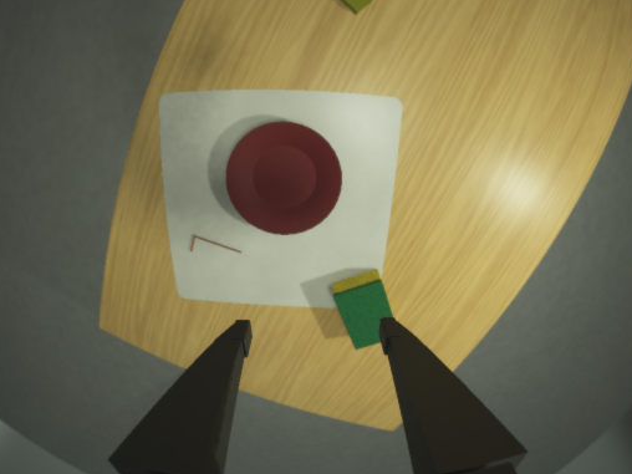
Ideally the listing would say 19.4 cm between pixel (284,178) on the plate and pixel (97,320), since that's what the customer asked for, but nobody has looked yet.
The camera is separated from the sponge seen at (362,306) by 47.3 cm.
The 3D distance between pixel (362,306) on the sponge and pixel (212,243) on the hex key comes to 23.8 cm.
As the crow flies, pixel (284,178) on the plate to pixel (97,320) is 180.9 cm.
